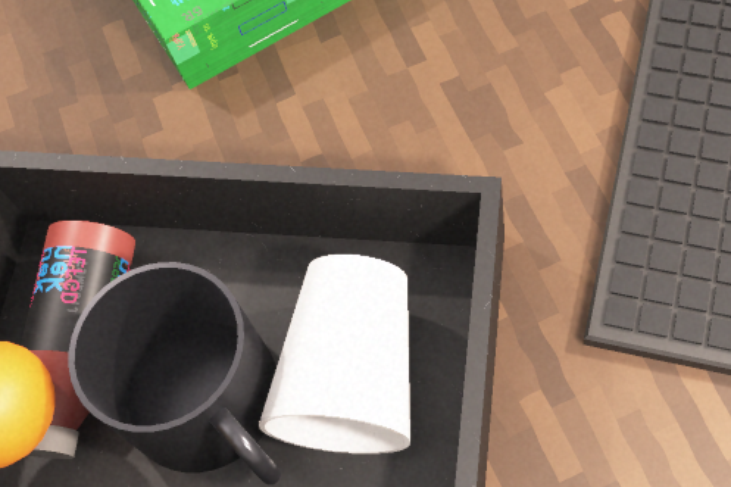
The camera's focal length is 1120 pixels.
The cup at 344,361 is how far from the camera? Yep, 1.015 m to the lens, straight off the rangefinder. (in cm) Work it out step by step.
Depth = 101.5 cm (as stated)
There's nothing to calculate: the depth is 101.5 cm.
